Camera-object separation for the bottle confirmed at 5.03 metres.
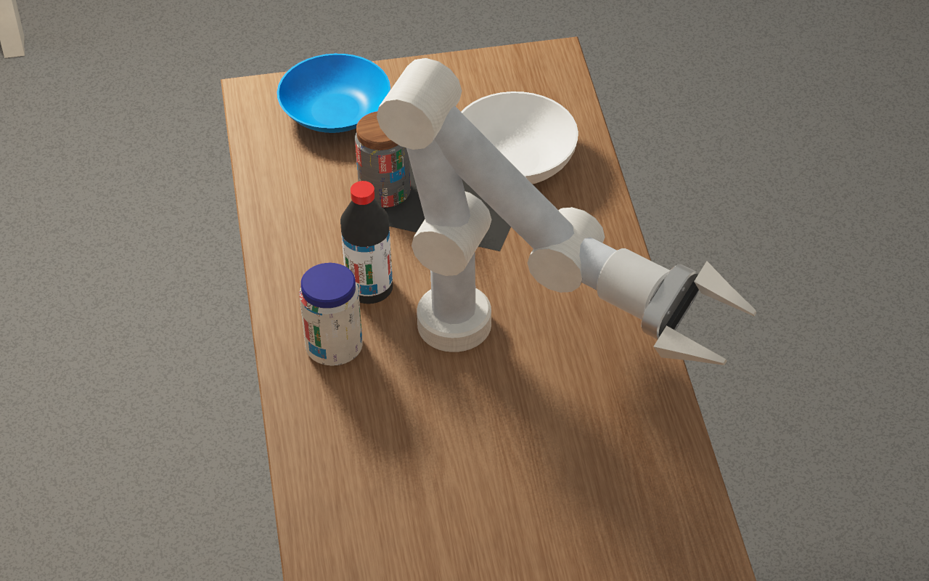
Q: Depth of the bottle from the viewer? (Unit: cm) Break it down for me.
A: Depth ~ 503.0 cm, as given
No estimate is needed, so the answer is 503.0 cm.
